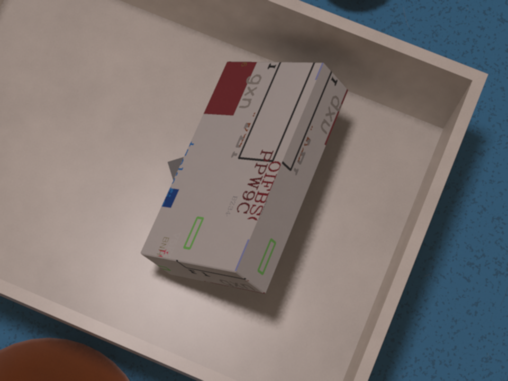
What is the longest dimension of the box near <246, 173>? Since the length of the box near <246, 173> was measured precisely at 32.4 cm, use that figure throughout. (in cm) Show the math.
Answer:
Actual span = 32.4 cm (your figure)
So the length is 32.4 cm.
